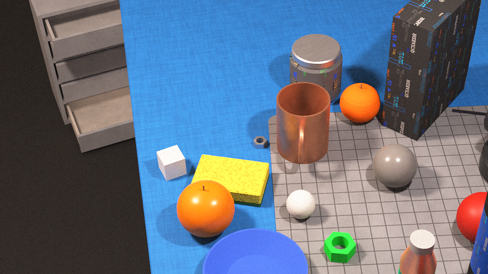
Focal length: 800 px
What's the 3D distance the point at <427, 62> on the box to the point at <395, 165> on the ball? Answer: roughly 16.2 cm
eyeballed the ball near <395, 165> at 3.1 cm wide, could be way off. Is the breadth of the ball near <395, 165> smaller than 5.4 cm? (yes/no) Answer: no
